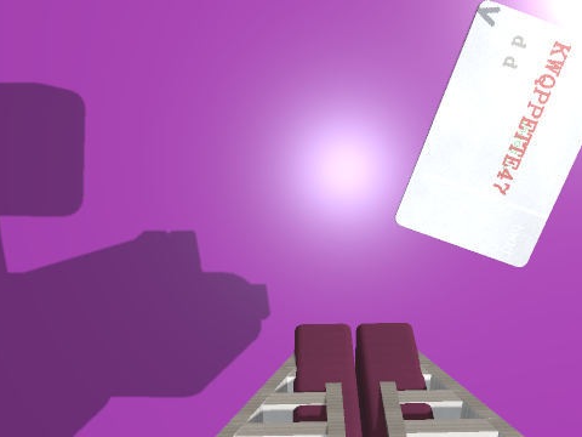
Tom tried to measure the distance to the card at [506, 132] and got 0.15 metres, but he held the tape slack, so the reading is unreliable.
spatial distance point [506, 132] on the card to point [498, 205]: 0.03 metres
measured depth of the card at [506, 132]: 0.22 metres
